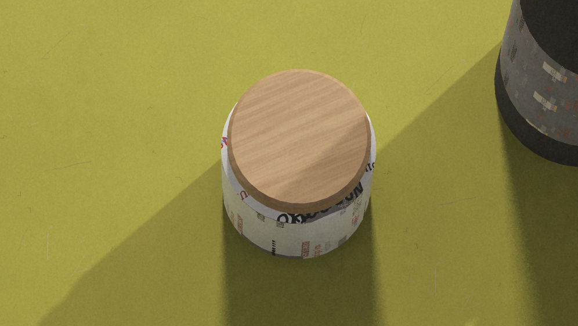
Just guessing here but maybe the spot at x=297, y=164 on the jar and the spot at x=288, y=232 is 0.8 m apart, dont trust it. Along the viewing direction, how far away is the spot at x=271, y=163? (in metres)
1.54 m

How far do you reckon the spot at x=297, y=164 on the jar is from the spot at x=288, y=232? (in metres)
0.05 m

